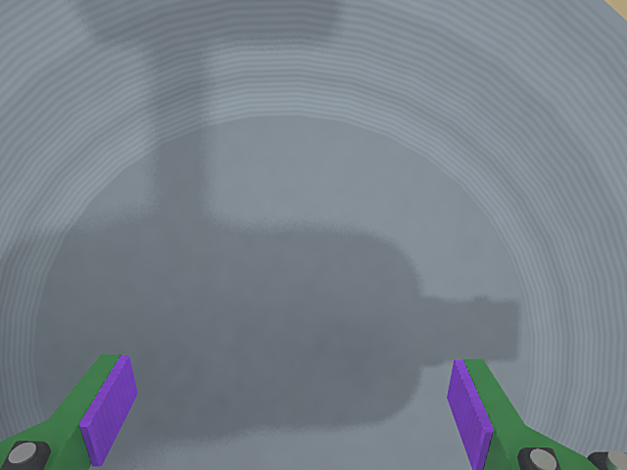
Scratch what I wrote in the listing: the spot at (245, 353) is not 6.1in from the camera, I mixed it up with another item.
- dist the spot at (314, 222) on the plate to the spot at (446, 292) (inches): 1.8
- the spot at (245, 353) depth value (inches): 5.2
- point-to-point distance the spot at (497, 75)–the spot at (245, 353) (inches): 4.3
